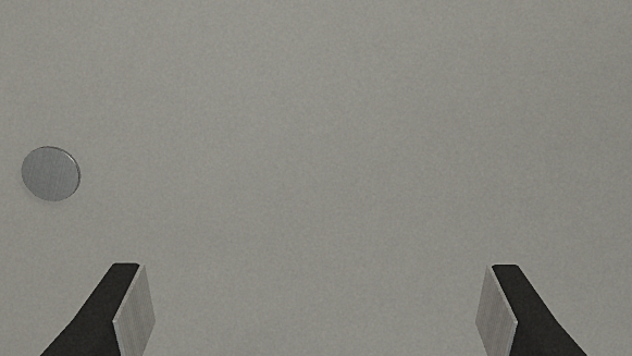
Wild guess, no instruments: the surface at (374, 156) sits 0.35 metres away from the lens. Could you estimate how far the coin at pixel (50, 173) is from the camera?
About 0.188 metres
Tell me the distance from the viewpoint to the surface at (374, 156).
About 0.193 metres
